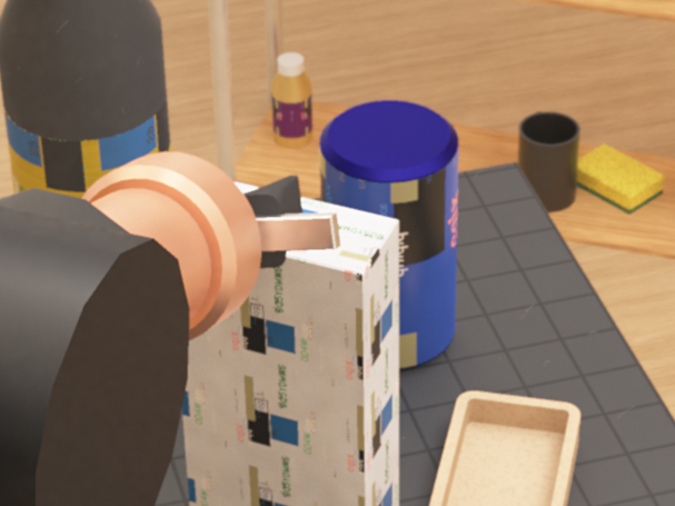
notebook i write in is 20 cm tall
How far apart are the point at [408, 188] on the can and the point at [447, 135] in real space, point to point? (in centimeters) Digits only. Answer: 3.7
